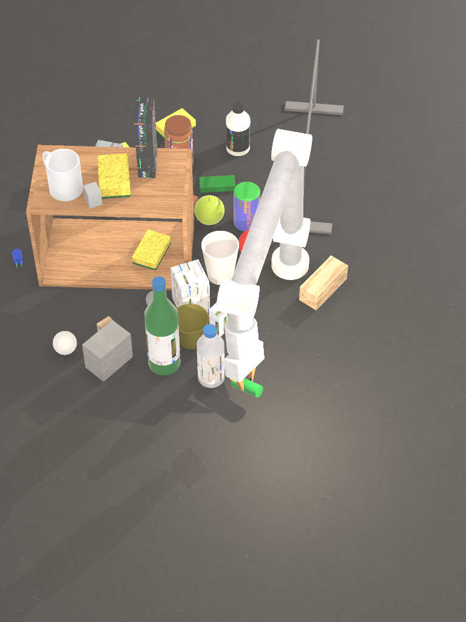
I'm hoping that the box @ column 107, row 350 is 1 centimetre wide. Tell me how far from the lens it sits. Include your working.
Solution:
Real span ≈ 13.7 cm
Opposite edges: (86, 368), (129, 332)
Apparent span = √((129 - 86)² + (368 - 332)²) = 56 px
Focal length ≈ 1380 px
Distance = focal length · real span / apparent span = 1380 · 13.7 / 56 = 337.6 cm
